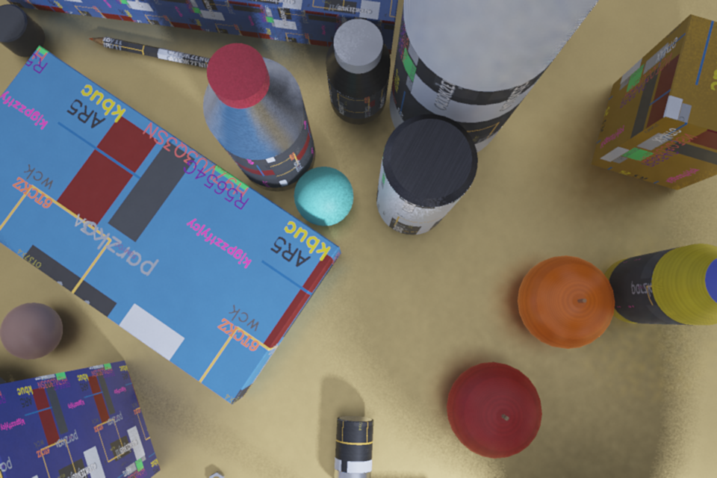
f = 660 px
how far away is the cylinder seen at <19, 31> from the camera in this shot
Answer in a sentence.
Relative to the camera, the cylinder seen at <19, 31> sits at a depth of 478 millimetres.

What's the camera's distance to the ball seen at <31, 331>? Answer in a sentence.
Measured from the camera, the ball seen at <31, 331> is 445 millimetres away.

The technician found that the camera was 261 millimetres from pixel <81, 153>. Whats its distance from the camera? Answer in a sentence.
The depth of pixel <81, 153> is 261 millimetres.

